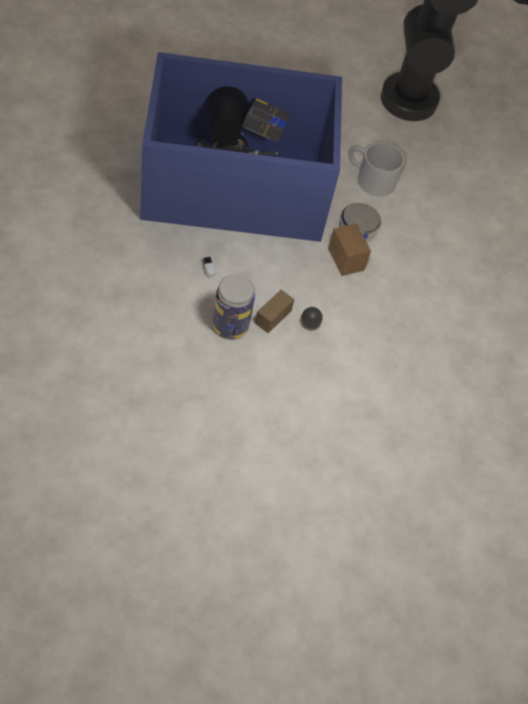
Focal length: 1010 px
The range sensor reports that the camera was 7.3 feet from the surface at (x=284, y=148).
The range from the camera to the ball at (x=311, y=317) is 6.4 feet.
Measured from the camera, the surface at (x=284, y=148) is 7.3 feet away.
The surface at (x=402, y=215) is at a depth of 7.1 feet.
